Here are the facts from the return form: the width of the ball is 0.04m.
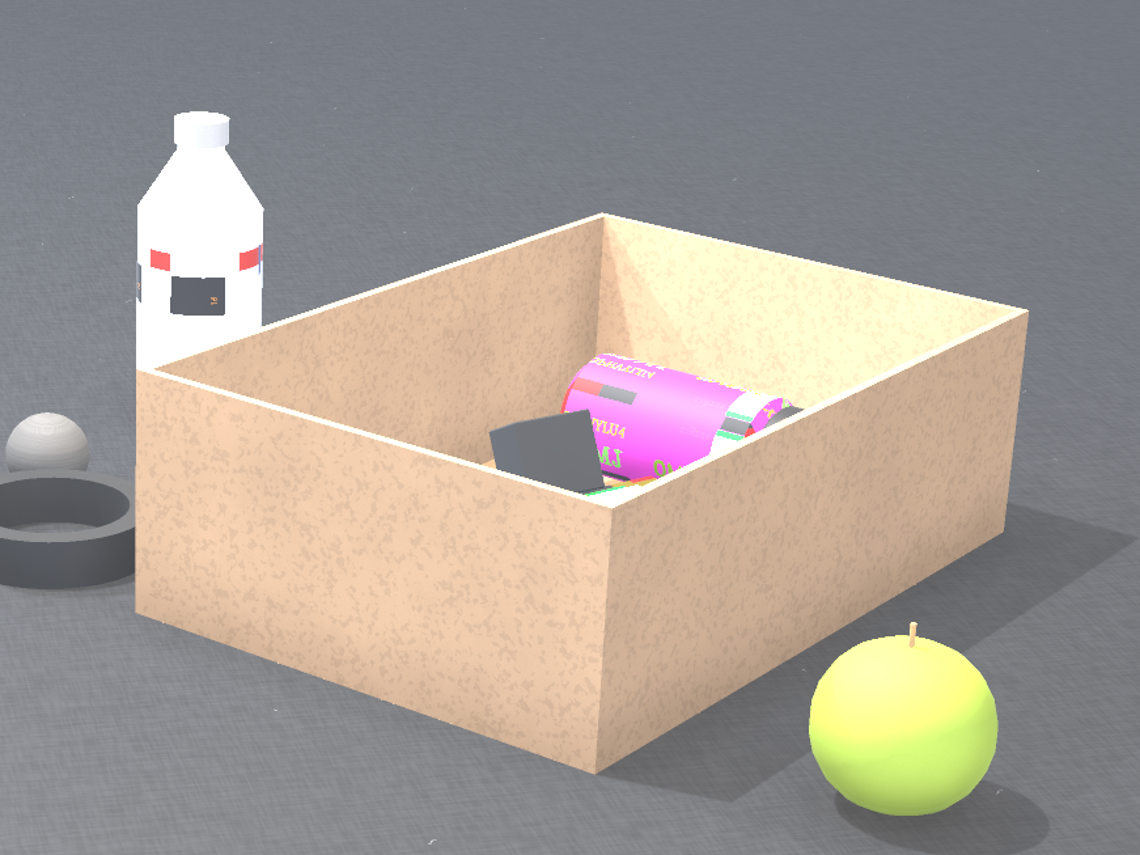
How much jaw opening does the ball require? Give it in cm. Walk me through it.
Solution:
True size = 4.0 cm (your figure)
No estimate is needed, so the answer is 4.0 cm.
